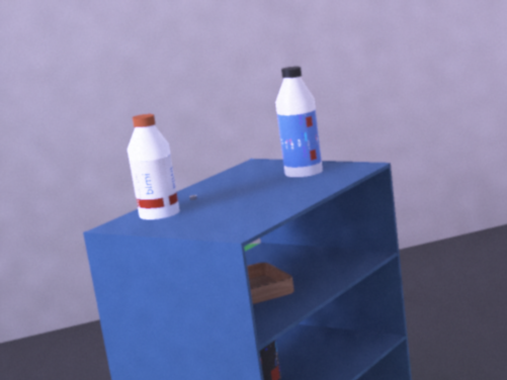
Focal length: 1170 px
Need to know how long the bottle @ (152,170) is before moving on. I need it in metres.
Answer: 0.15 meters.
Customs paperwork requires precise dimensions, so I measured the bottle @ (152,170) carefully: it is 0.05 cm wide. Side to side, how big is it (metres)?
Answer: It looks closer to 0.05 meters, so I'd double-check that 0.05 cm.
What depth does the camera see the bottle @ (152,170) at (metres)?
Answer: The bottle @ (152,170) sits about 1.62 meters away.
